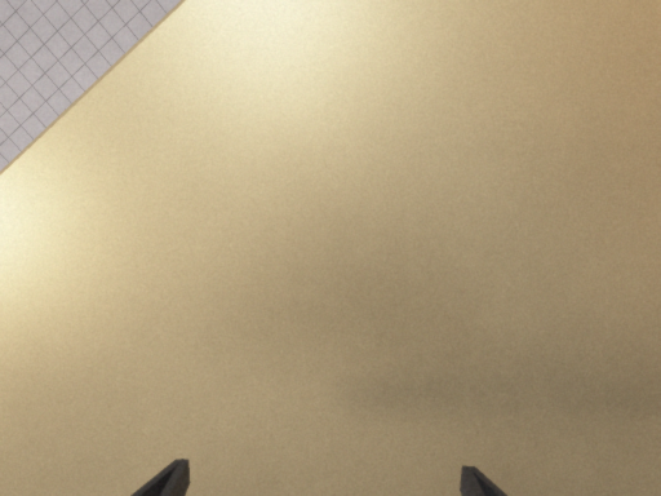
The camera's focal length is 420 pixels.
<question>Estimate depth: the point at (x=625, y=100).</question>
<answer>5.3 in</answer>
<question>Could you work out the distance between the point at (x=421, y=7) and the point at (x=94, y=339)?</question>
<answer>6.3 in</answer>
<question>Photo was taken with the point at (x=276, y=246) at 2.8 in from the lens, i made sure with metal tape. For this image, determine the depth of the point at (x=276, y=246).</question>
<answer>2.8 in</answer>
